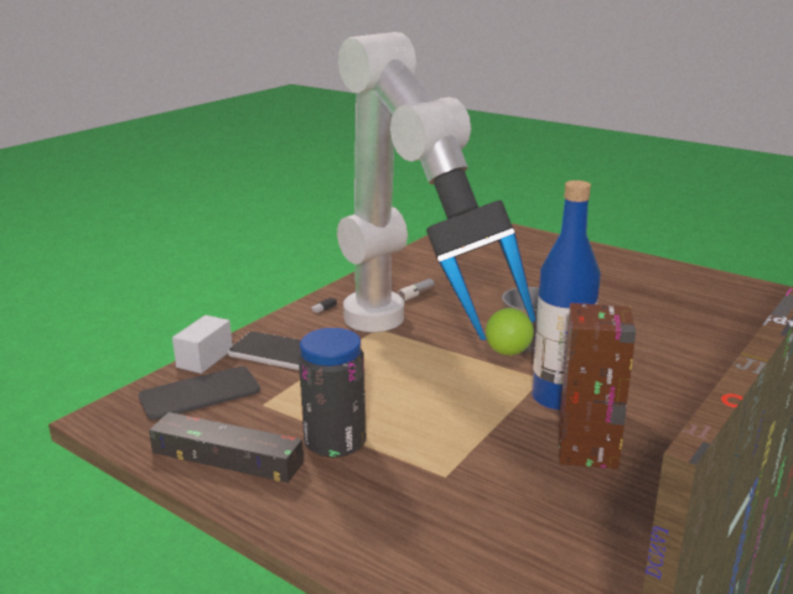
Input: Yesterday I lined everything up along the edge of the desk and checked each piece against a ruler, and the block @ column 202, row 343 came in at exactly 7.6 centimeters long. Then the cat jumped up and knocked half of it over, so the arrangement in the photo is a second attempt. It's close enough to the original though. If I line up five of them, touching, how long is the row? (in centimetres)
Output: 38 centimetres.
